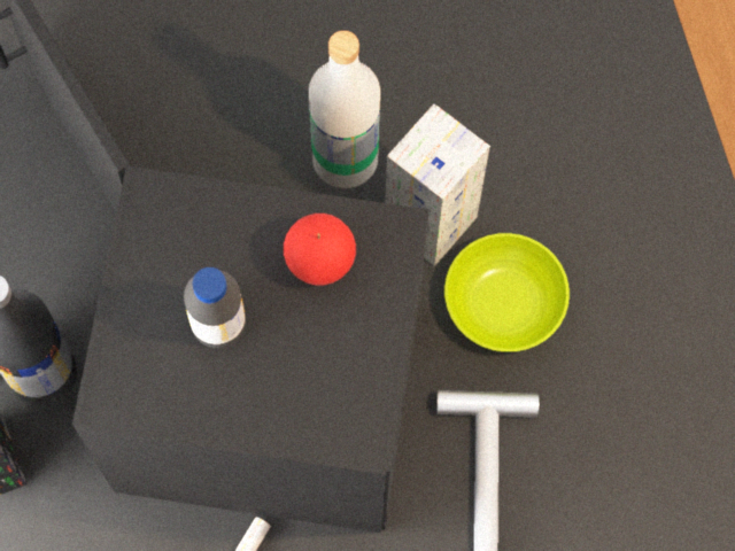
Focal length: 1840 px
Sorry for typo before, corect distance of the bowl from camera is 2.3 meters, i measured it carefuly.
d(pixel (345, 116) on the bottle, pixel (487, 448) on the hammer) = 0.4 meters
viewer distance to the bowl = 2.3 meters
